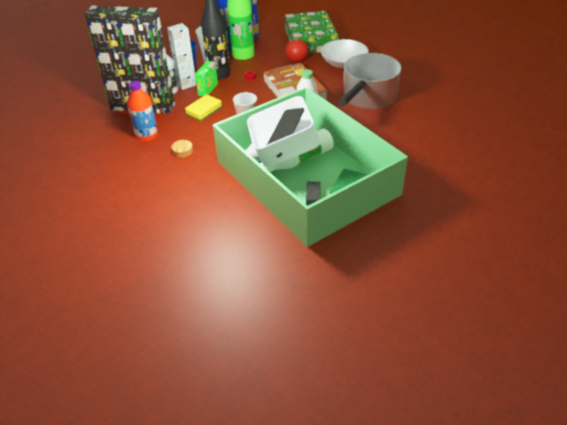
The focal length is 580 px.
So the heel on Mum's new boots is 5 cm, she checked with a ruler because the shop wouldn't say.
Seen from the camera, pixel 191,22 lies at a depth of 220 cm.
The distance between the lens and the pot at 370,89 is 169 cm.
